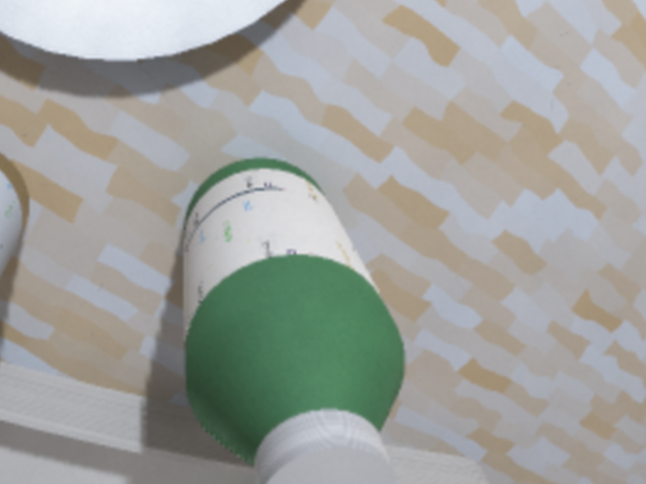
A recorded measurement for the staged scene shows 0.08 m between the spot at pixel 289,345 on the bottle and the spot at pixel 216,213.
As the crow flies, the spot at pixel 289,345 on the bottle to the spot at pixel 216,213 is 0.08 m.
